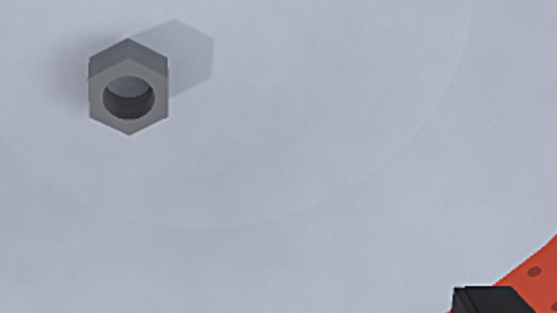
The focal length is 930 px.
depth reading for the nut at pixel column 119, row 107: 23 cm
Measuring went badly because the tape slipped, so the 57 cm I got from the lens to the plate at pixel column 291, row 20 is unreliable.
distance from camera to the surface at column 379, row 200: 26.2 cm
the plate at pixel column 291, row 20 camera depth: 22.8 cm
